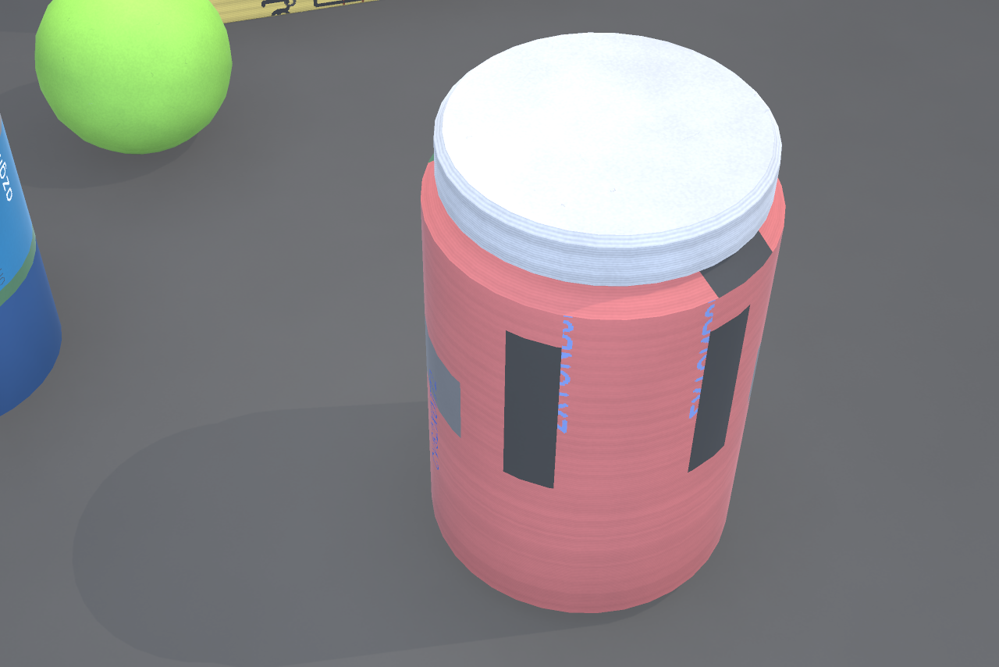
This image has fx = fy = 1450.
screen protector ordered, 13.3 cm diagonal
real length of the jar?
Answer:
Somewhere around 15.5 cm.
